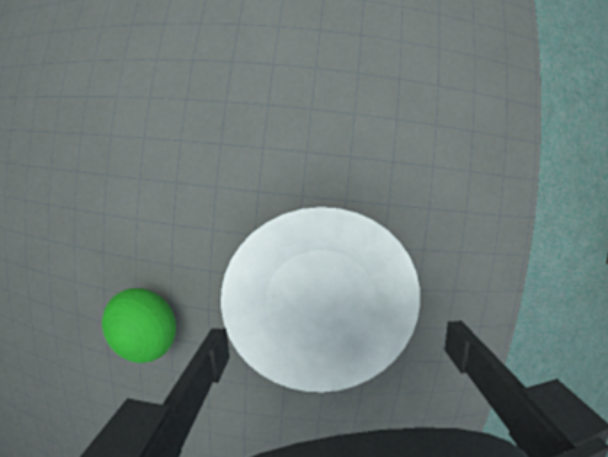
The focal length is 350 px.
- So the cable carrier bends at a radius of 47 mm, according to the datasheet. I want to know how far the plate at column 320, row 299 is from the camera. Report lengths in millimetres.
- 306 mm
